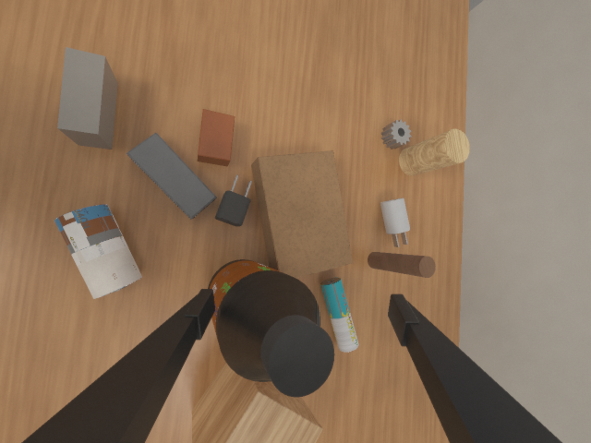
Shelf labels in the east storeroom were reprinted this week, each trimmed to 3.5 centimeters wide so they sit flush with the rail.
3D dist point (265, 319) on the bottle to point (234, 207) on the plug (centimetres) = 11.9
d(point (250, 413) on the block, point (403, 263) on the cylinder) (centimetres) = 17.3
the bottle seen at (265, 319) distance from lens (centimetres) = 13.2
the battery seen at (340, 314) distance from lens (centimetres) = 26.7
